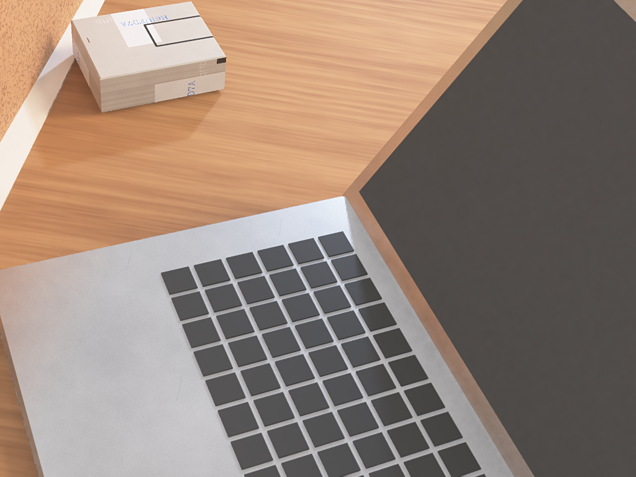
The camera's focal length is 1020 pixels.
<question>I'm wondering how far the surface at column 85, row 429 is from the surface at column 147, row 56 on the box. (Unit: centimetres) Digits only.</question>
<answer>27.5</answer>
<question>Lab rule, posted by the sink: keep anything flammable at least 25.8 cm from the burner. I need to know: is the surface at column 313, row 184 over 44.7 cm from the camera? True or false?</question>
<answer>True.</answer>
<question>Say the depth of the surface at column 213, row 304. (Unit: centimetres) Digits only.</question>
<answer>55.2</answer>
